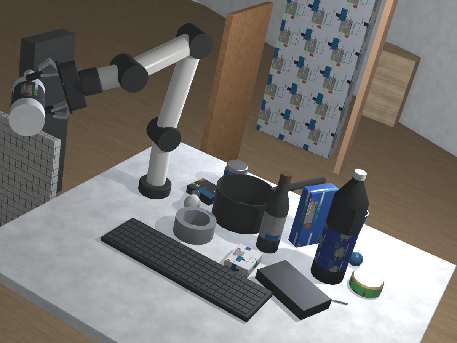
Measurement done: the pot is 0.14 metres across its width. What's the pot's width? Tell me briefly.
The true width of the pot is 0.14 metres.
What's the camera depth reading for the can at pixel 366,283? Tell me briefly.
In camera coordinates, the can at pixel 366,283 has a depth of 1.67 metres.
